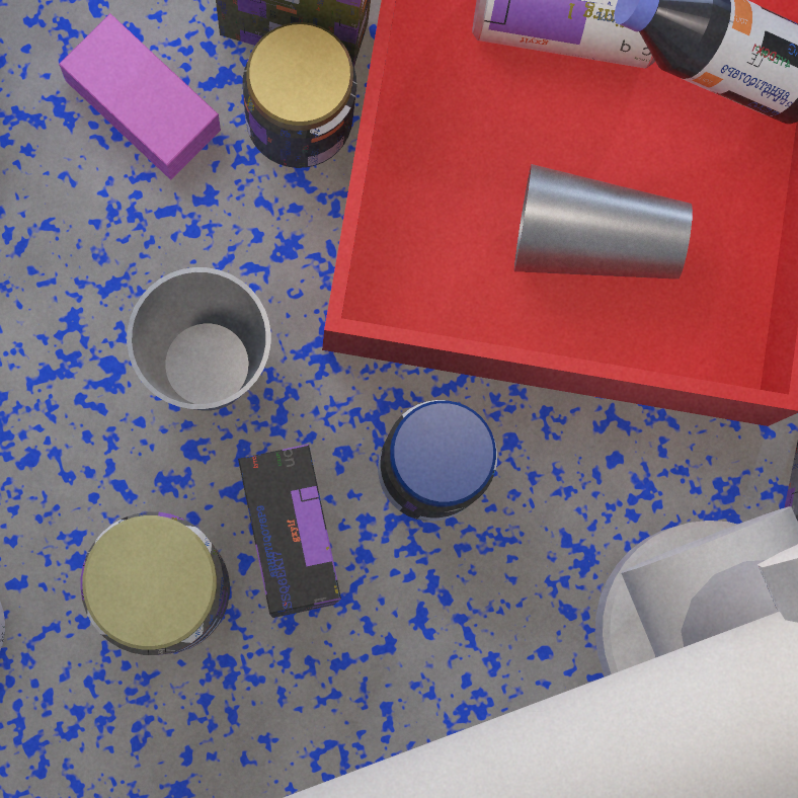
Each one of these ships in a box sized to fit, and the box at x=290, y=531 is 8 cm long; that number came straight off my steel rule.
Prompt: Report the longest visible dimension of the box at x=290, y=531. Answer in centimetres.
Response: 8

